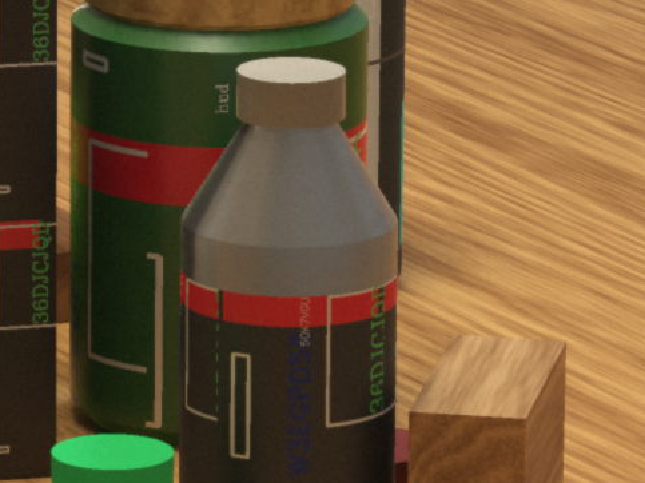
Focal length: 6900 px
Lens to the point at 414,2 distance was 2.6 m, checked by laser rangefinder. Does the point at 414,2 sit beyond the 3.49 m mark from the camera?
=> No
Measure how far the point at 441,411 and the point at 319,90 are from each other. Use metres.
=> 0.1 m
